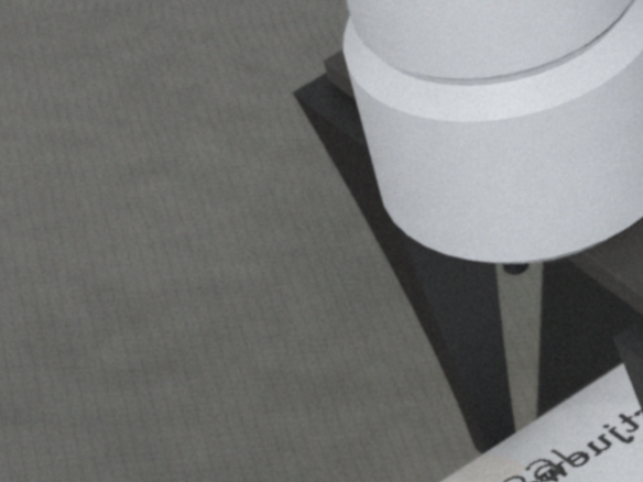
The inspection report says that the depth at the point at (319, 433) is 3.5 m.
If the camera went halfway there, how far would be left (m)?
1.75 m

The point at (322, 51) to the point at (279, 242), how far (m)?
0.626 m

